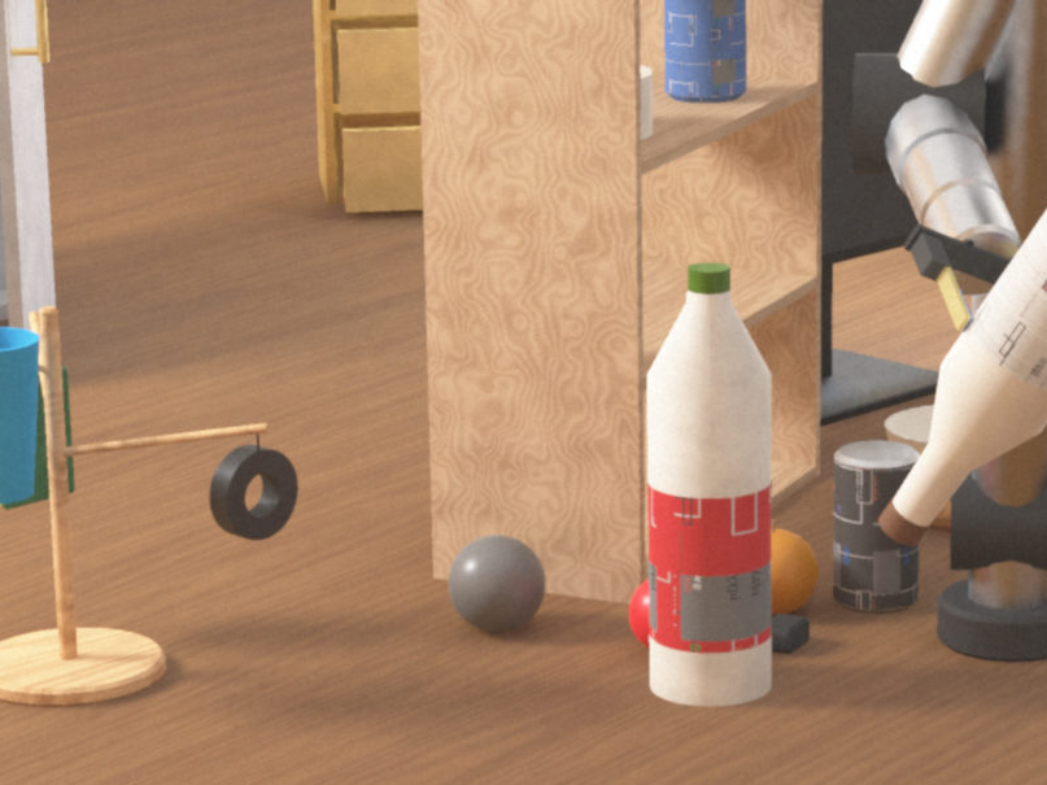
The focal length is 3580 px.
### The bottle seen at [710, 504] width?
My estimate is 0.09 meters.

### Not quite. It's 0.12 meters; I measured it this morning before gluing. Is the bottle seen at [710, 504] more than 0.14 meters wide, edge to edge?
Nope

